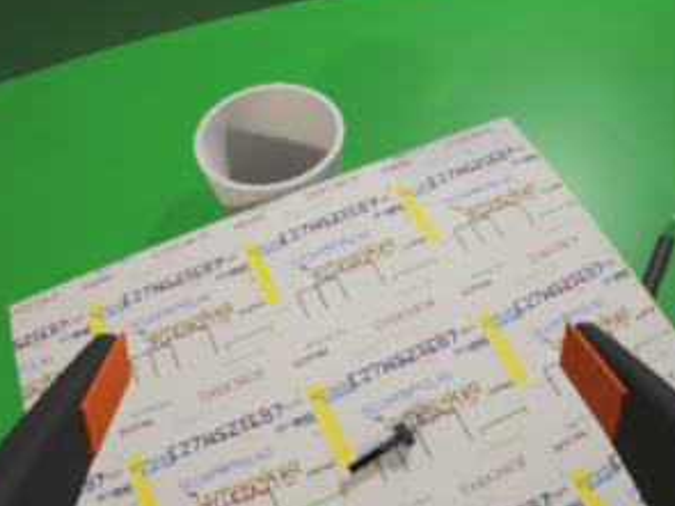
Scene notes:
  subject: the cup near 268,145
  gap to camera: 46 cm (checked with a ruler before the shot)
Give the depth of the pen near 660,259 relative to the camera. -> 43.6 cm.
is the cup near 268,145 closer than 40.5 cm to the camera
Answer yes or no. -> no
